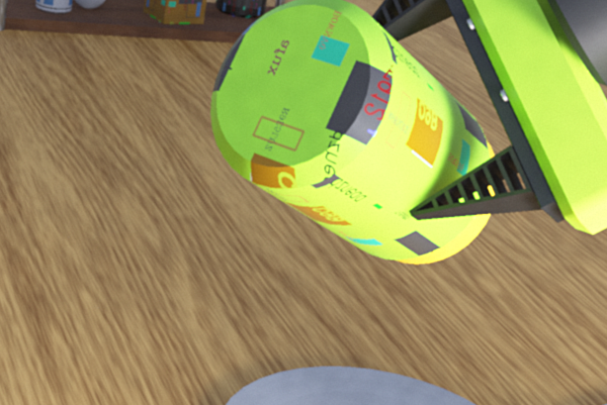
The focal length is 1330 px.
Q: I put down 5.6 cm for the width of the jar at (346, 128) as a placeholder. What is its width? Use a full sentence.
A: The jar at (346, 128) has a width of 7.1 cm.
